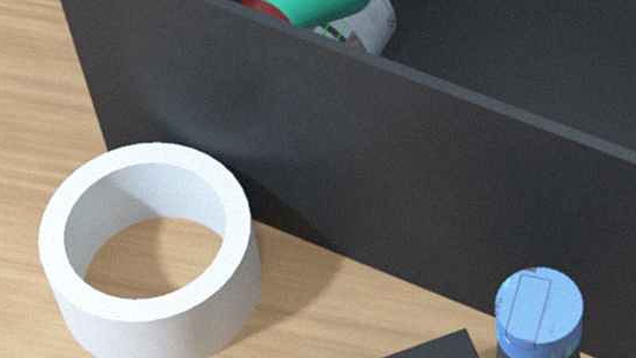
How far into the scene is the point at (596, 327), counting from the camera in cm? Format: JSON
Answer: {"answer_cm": 88.3}
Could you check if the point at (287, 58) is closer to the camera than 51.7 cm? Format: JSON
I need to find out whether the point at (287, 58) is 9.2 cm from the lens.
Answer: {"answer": false}
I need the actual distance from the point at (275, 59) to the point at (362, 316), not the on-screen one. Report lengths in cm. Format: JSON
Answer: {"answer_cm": 15.6}
